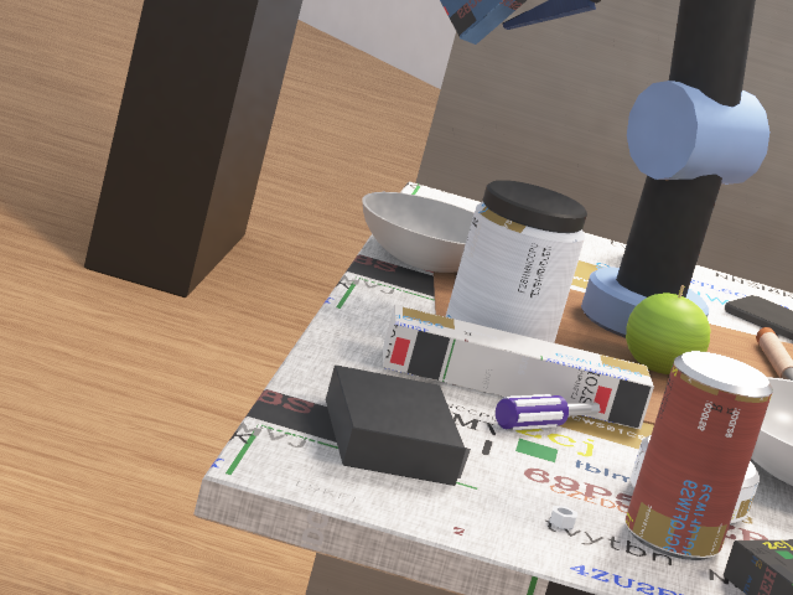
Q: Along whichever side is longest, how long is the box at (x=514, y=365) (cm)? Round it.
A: 20 centimeters
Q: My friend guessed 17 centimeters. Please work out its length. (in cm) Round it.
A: 20 centimeters
